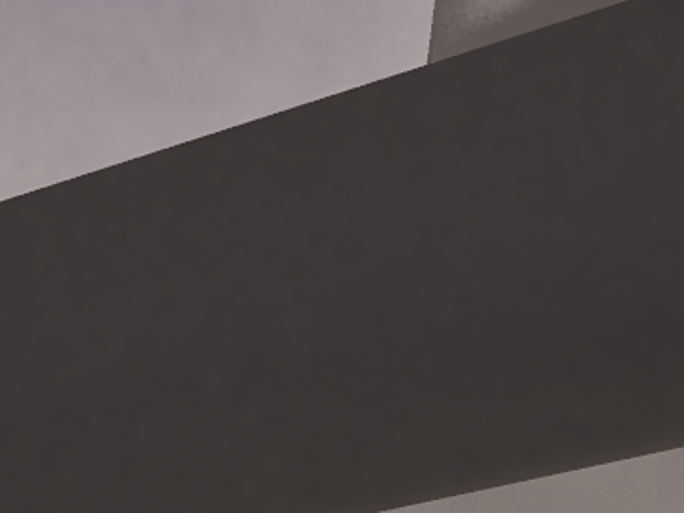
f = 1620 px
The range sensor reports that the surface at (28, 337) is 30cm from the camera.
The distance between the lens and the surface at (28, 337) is 30cm.
